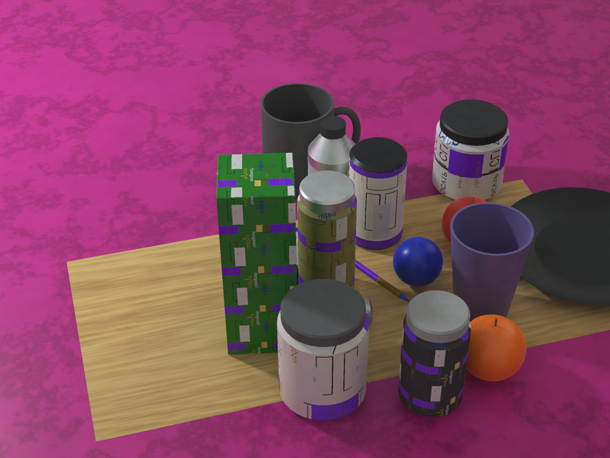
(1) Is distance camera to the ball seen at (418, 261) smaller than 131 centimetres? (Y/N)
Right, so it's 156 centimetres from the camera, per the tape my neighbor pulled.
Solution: N.
